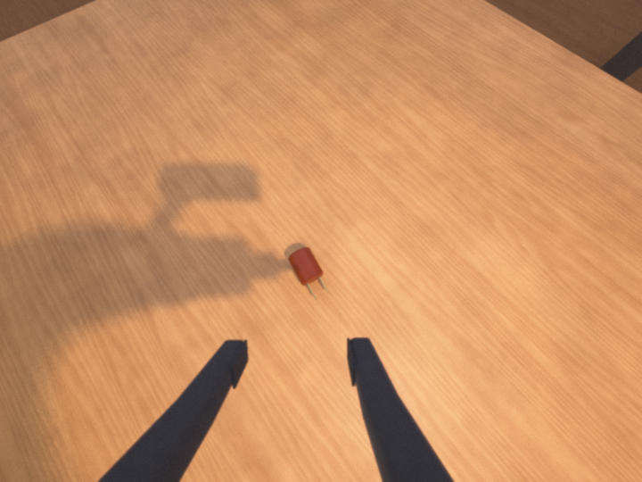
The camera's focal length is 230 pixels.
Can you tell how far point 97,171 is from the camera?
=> 276 millimetres
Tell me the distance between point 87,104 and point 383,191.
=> 404 millimetres
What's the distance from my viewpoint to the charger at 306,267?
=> 212 millimetres
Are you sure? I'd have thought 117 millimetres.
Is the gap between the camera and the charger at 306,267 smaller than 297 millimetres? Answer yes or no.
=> Yes
